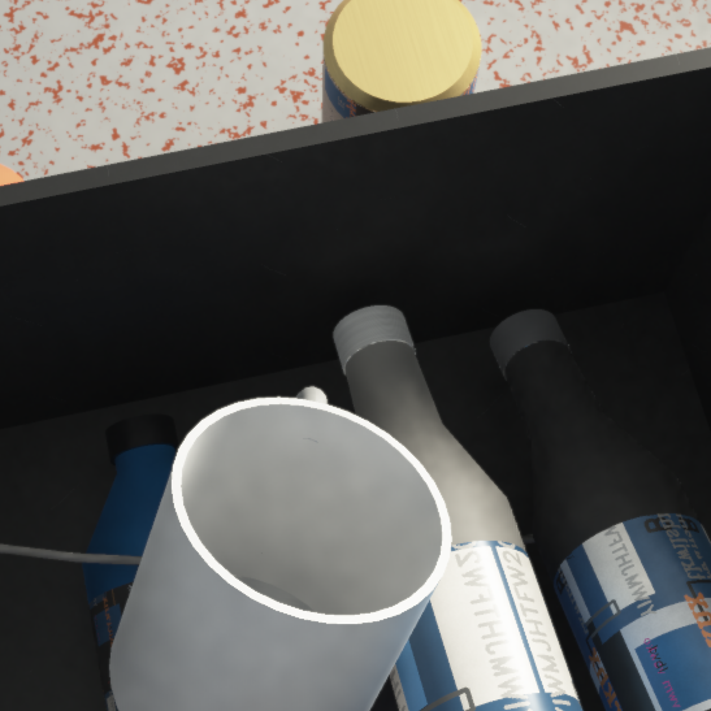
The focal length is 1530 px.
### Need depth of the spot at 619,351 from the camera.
The spot at 619,351 sits about 71 cm away.

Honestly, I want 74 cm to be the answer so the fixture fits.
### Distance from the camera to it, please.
71 cm, roughly.

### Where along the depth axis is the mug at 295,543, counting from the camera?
Around 56 cm.

